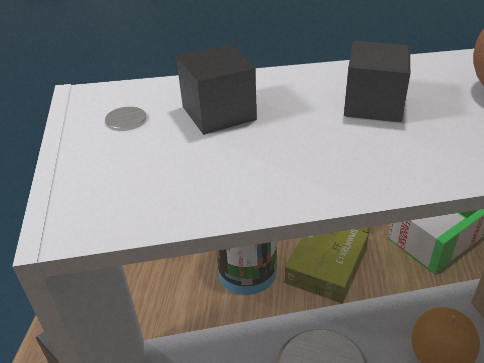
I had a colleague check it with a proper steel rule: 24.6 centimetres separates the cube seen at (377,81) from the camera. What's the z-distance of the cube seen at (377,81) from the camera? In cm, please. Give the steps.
Depth = 24.6 cm (your figure)
No estimate is needed, so the answer is 24.6 cm.
